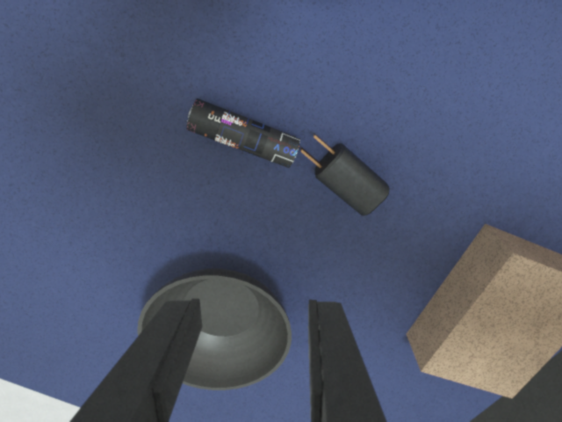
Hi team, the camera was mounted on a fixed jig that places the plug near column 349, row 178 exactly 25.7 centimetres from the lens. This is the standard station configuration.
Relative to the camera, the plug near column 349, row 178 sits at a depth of 25.7 centimetres.
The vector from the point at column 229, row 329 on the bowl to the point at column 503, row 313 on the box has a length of 21.7 centimetres.
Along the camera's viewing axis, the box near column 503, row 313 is 28.4 centimetres out.
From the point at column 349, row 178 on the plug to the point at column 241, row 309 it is 14.9 centimetres.
